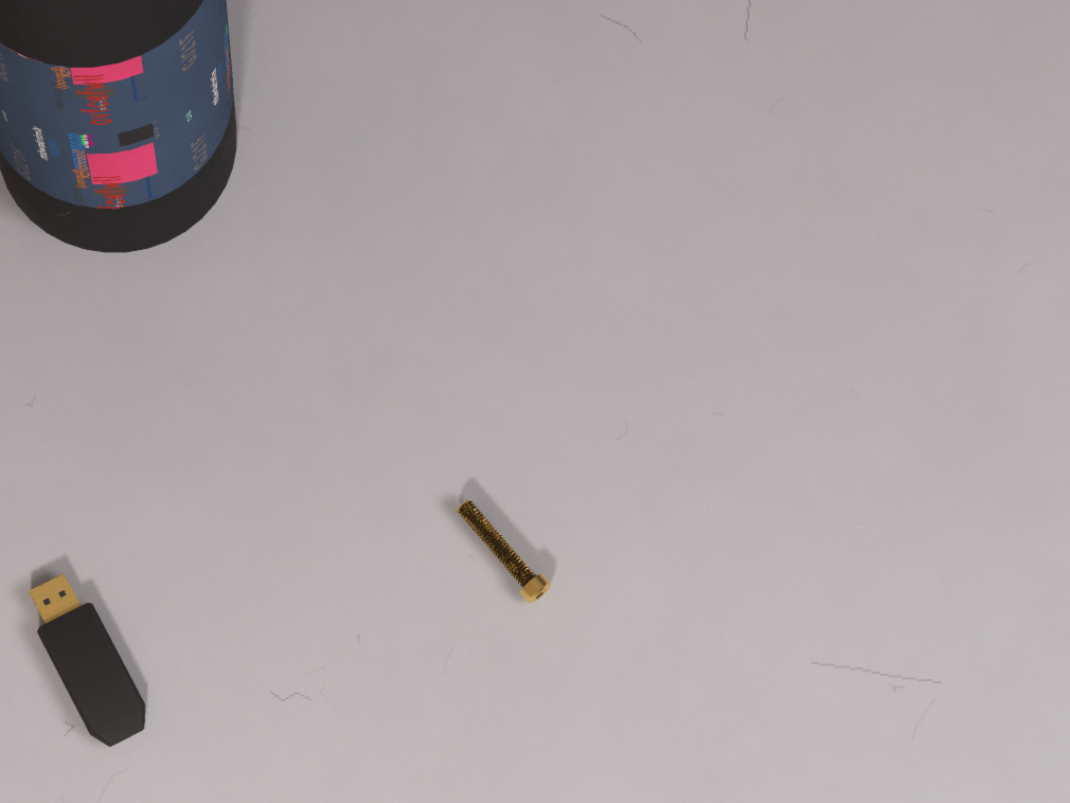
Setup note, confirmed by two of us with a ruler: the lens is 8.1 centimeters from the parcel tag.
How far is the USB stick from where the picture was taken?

114 centimeters.

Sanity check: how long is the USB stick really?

5.4 centimeters.

